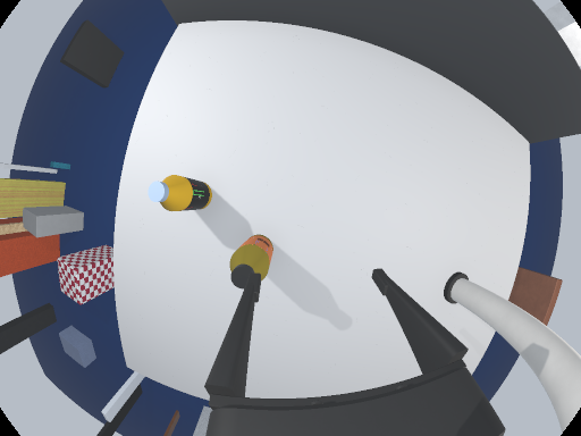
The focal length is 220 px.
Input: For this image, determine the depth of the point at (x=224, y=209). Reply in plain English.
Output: The distance between the lens and the point at (x=224, y=209) is 434 millimetres.
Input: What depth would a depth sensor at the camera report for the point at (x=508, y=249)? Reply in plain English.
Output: The point at (x=508, y=249) sits 464 millimetres from the camera.
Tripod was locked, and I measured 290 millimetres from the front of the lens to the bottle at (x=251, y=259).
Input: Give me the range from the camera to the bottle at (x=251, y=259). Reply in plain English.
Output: The range from the camera to the bottle at (x=251, y=259) is 290 millimetres.
